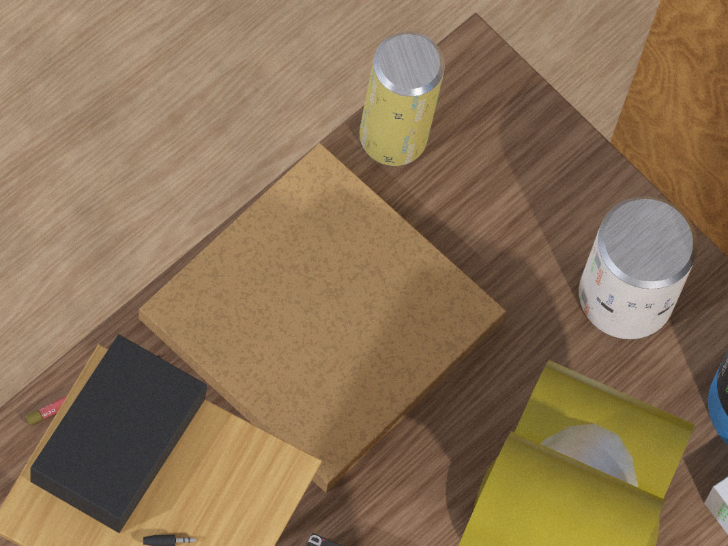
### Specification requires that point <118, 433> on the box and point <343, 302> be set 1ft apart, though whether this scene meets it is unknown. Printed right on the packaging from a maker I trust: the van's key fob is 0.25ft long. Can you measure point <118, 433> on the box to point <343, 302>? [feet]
1.2

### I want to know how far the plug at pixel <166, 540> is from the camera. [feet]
7.8

